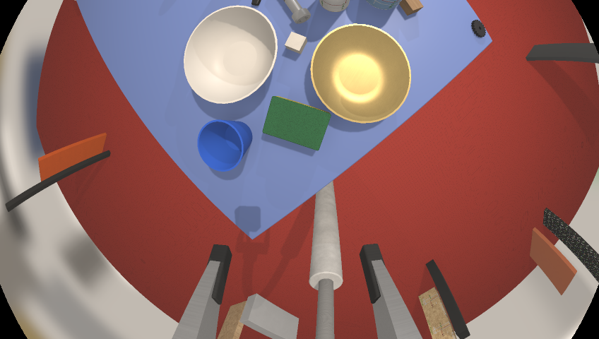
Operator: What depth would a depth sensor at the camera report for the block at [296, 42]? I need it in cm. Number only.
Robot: 27.9
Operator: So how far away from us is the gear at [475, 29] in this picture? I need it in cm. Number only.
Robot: 22.3
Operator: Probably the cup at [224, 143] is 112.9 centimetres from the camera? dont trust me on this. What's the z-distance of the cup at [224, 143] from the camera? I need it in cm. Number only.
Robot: 36.7
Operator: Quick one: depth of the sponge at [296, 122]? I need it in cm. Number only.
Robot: 31.9
